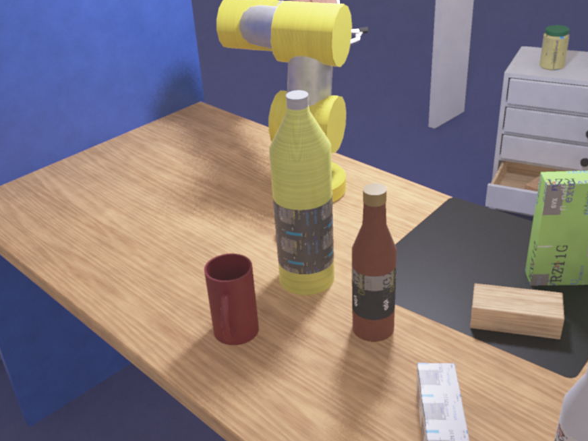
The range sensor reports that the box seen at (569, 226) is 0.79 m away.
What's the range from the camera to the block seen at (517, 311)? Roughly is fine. 0.76 m
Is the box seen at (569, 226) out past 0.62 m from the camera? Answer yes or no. yes
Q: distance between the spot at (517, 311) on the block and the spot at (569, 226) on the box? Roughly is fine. 0.12 m
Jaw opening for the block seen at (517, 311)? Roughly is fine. 0.05 m
